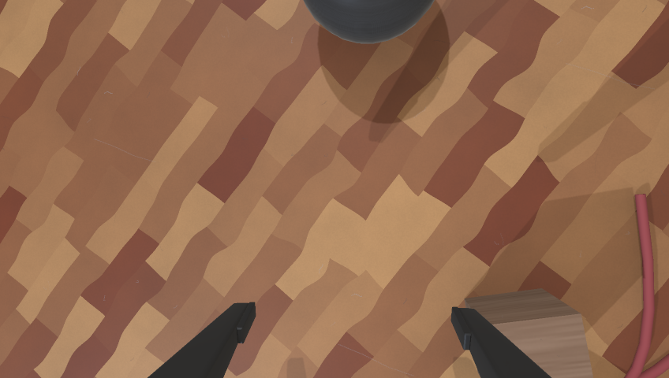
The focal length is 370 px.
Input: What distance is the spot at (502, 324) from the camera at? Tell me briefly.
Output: Estimated at 15.8 cm.
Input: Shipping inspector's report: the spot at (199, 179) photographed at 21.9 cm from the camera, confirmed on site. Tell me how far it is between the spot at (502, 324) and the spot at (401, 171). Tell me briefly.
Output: 8.8 cm
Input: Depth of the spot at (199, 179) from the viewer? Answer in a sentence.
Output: It's 21.9 cm away.
